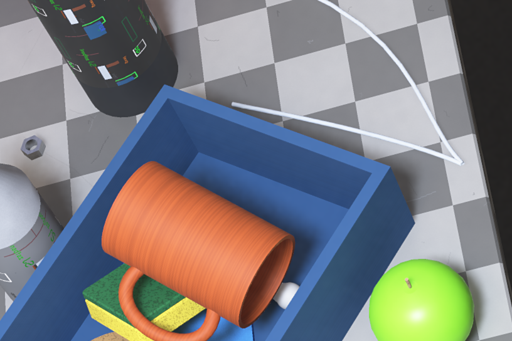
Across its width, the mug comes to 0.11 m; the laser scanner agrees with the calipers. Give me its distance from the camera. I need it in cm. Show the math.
Physical span ≈ 11.0 cm (given)
Edge pixels: (104, 224), (264, 310)
Span in the image = √((264 - 104)² + (310 - 224)²) = 182 px
Focal length ≈ 2020 px
Depth = focal length · physical span / span in the image = 2020 · 11.0 / 182 = 122.1 cm
